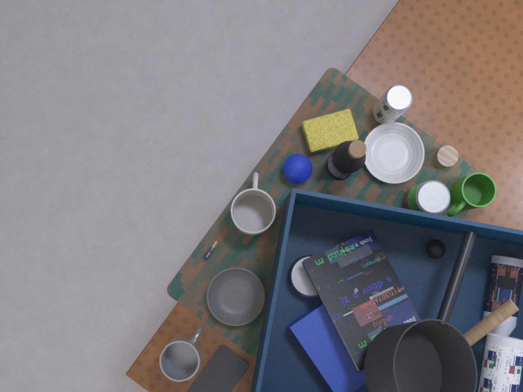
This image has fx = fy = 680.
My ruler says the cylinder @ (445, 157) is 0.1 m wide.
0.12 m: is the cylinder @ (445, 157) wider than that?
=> No.
